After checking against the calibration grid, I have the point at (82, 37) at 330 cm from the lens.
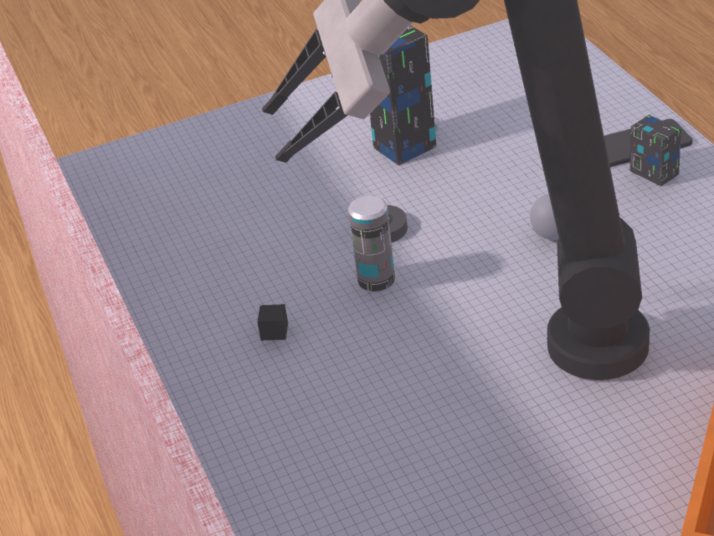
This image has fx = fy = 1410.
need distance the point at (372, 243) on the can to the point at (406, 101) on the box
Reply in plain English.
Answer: The direct distance between the point at (372, 243) on the can and the point at (406, 101) on the box works out to 25 cm.
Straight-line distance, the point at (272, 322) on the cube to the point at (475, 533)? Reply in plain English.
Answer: The vector from the point at (272, 322) on the cube to the point at (475, 533) has a length of 34 cm.
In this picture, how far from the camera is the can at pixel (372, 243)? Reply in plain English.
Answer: The can at pixel (372, 243) has a depth from the camera of 148 cm.
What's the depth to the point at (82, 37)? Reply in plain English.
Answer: The point at (82, 37) sits 330 cm from the camera.
